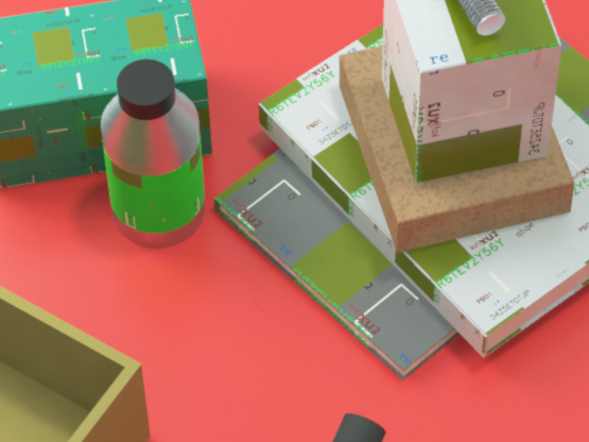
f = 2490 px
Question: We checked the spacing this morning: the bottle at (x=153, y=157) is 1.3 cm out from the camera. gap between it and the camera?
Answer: Roughly 1.3 metres. The 1.3 cm figure must have the wrong number or unit.

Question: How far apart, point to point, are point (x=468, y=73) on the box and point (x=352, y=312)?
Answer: 0.16 metres

